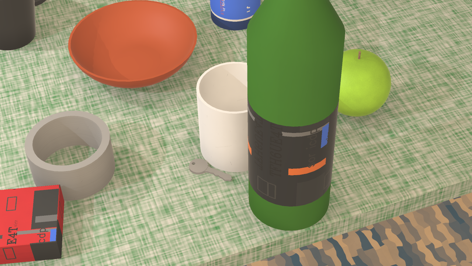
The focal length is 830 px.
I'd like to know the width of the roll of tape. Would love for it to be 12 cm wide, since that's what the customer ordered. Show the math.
Distance ≈ 90.2 cm
Endpoints: (29, 164), (111, 146)
Size in the image = √((111 - 29)² + (164 - 146)²) = 84 px
Real size = distance × size in the image / focal length = 90.2 × 84 / 830 = 9.1 cm
